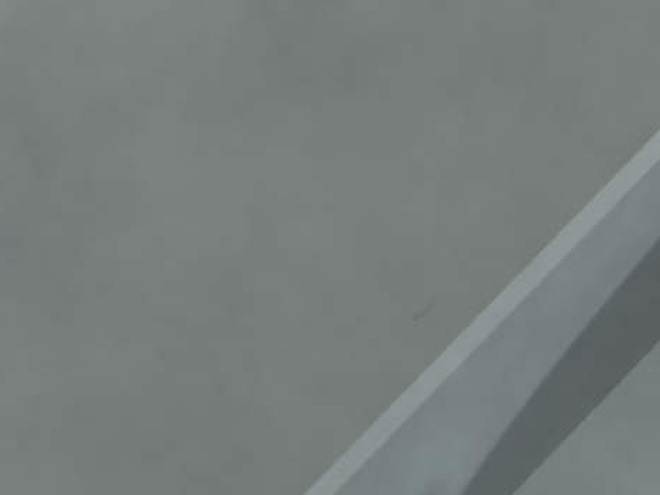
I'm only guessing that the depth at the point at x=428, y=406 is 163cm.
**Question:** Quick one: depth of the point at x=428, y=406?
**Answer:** 144cm

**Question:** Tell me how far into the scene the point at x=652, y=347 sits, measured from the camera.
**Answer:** 156cm

